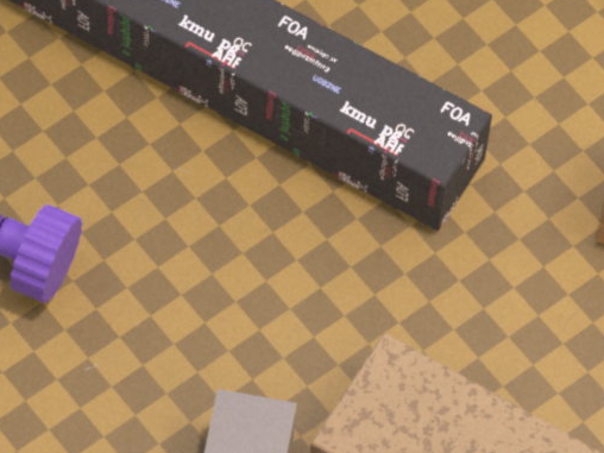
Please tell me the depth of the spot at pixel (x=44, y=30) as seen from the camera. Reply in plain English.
184 cm or so.
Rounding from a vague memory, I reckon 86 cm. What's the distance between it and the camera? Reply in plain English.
184 cm or so.
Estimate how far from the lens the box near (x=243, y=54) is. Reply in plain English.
The box near (x=243, y=54) sits about 180 cm away.
